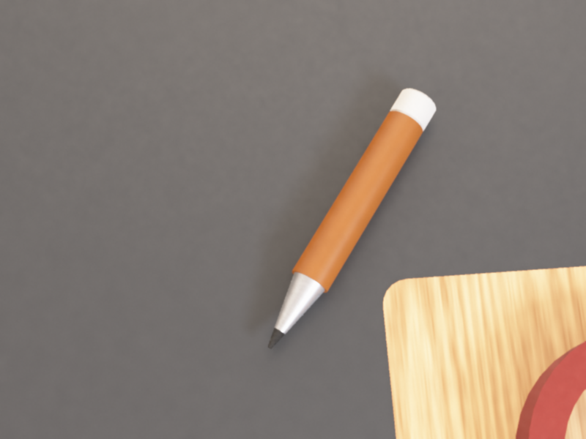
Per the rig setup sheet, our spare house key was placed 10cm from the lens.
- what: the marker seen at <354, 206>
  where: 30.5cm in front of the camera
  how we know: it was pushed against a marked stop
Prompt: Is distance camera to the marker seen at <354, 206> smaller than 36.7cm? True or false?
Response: True

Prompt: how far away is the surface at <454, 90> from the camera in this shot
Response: Around 32.9cm

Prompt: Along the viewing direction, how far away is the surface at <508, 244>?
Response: Around 31.5cm

